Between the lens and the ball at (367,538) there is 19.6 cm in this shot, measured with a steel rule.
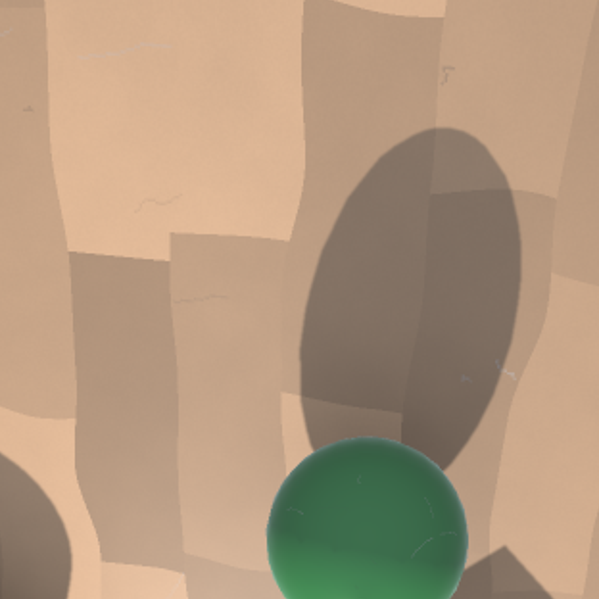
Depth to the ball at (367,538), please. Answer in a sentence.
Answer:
The depth of the ball at (367,538) is 19.6 cm.
